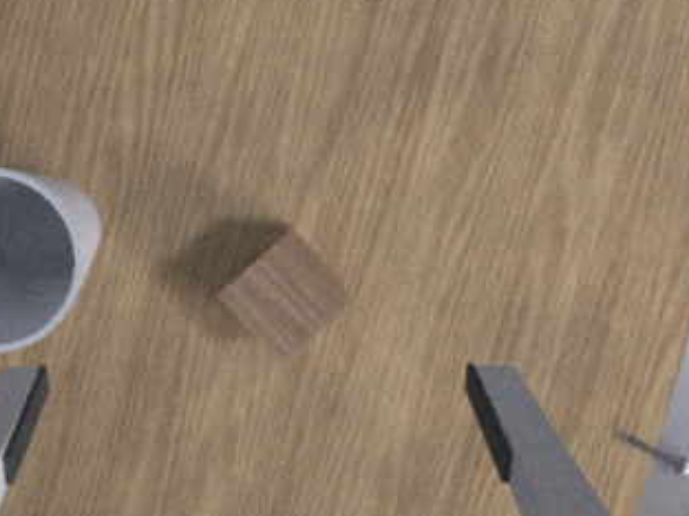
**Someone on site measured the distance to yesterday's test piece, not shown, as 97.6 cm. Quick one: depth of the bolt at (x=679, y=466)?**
approx. 47.2 cm

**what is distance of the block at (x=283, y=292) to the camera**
approx. 41 cm

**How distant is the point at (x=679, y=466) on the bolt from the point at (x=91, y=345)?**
approx. 29 cm

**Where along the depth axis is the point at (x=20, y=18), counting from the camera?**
approx. 42.1 cm

